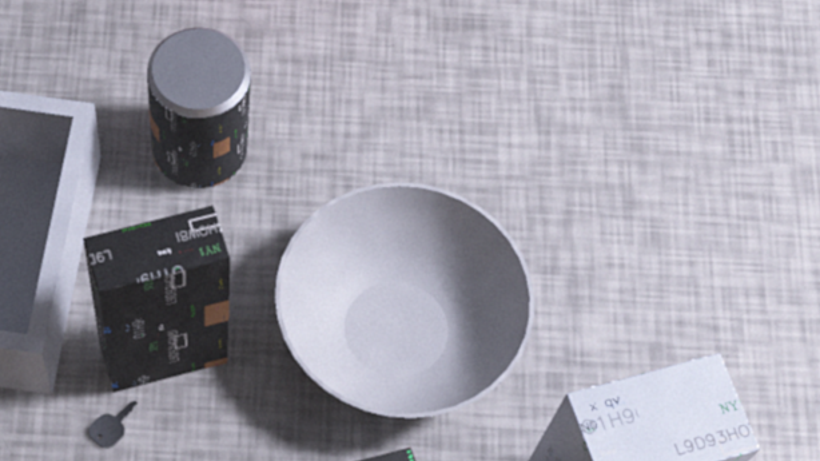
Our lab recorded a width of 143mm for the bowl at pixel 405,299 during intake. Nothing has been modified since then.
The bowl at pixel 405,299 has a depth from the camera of 940mm.
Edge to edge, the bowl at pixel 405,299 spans 143mm.
